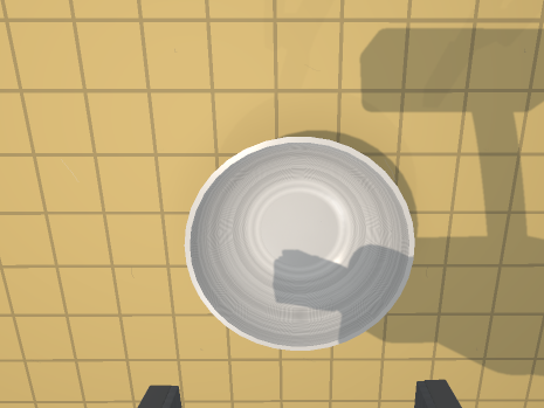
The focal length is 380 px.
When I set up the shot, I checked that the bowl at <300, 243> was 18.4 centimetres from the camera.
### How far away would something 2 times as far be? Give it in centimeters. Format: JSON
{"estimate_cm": 36.8}

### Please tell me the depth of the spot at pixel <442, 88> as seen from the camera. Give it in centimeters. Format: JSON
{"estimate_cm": 16.4}

